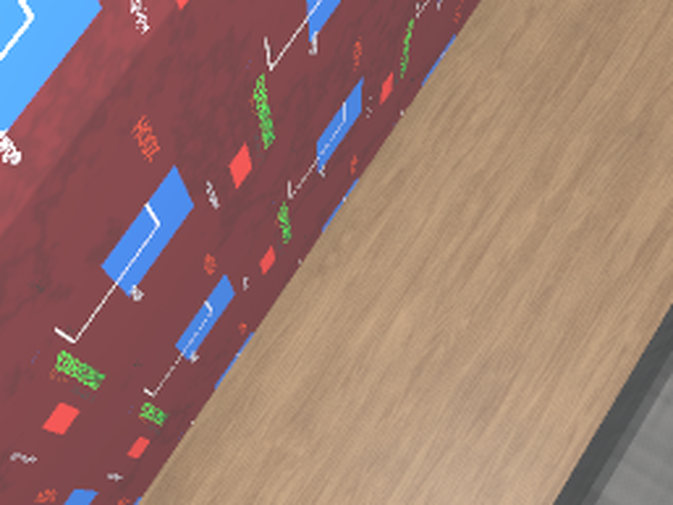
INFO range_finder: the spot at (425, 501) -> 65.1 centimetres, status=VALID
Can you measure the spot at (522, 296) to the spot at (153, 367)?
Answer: 33.9 centimetres
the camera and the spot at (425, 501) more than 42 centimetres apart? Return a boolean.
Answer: True
